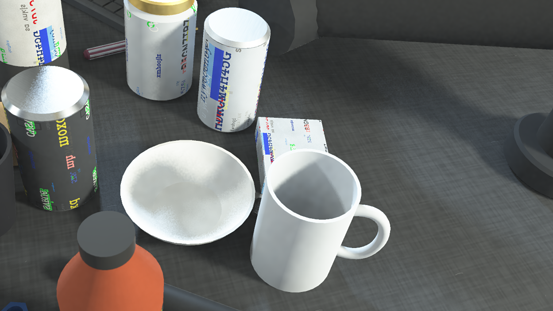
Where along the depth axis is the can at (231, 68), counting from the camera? 549 millimeters
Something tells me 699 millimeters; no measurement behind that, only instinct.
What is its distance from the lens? 549 millimeters
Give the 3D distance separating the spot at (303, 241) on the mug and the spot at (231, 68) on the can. 199 millimeters
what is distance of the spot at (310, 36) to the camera 603 millimeters
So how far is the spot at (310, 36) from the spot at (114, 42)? 255 millimeters
